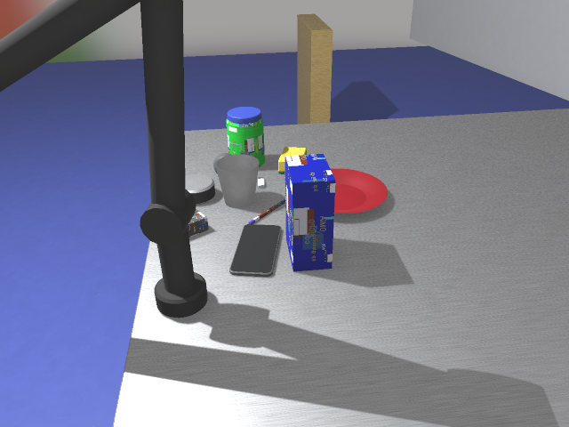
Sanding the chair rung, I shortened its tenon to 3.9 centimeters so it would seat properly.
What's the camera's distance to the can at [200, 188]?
103.4 centimeters.

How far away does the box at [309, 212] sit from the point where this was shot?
78.3 centimeters.

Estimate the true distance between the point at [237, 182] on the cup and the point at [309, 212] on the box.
25 centimeters.

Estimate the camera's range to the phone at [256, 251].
88 centimeters.

